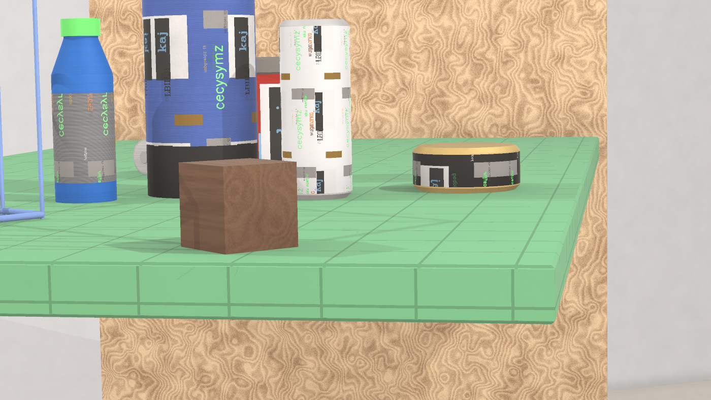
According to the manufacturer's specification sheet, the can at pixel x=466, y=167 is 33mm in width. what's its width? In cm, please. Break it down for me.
Real size = 3.3 cm, as given
No estimate is needed, so the answer is 3.3 cm.
